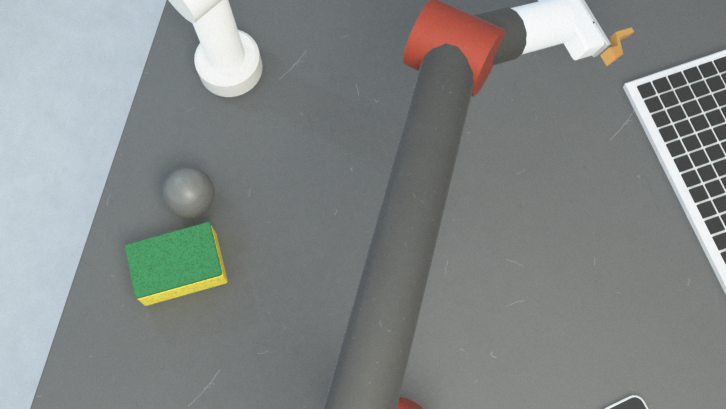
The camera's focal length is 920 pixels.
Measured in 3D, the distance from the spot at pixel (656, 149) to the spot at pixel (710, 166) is 6 cm.
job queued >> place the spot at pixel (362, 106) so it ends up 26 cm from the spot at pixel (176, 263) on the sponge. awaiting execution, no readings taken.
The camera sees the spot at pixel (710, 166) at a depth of 101 cm.
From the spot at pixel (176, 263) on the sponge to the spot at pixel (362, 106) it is 28 cm.
